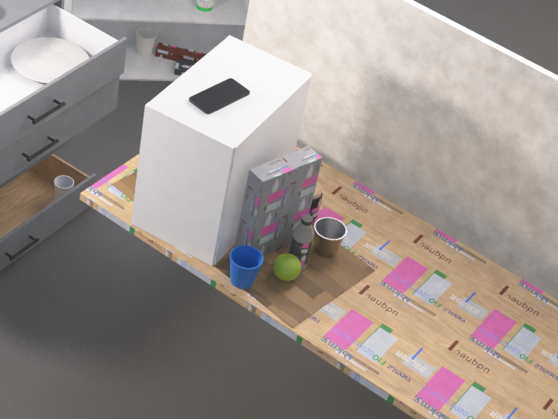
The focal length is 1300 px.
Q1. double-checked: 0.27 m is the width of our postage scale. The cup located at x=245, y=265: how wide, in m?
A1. about 0.08 m

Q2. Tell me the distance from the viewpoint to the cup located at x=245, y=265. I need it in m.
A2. about 3.39 m

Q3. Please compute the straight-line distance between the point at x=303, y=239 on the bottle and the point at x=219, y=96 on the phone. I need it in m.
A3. about 0.43 m

